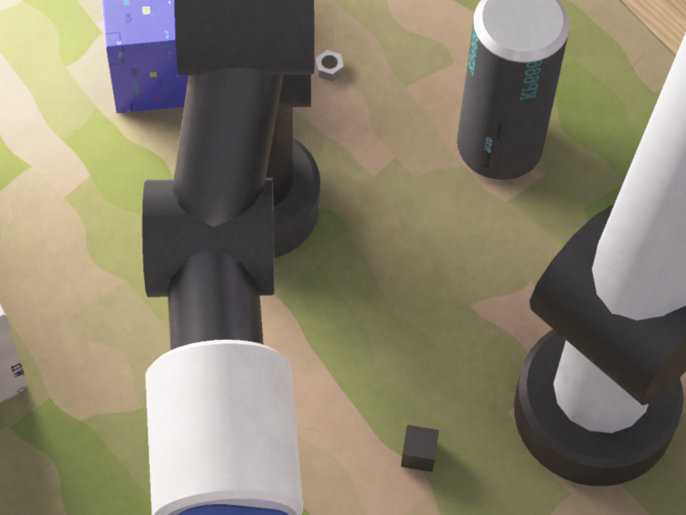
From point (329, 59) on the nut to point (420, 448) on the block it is 27.5cm.
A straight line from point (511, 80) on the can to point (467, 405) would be 18.6cm long.
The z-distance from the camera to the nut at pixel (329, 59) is 116cm.
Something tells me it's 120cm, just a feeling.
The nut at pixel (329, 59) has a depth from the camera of 116cm.
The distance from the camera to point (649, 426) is 101cm.
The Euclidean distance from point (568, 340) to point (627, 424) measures 9.6cm.
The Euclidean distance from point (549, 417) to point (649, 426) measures 5.5cm.
